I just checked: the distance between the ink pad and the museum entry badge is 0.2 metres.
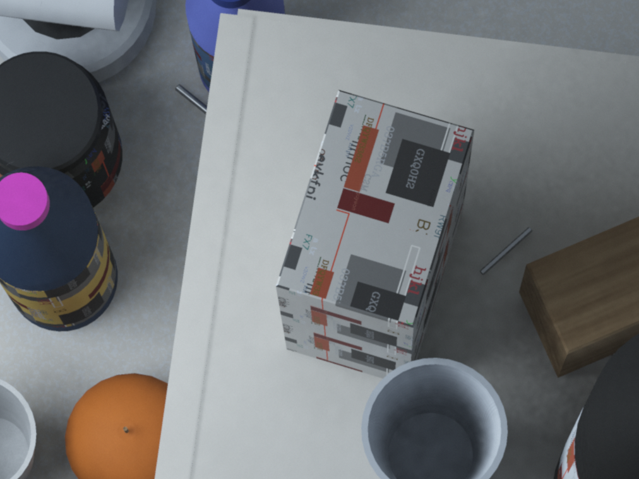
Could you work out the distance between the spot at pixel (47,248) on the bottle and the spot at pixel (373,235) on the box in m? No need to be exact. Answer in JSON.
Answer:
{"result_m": 0.4}
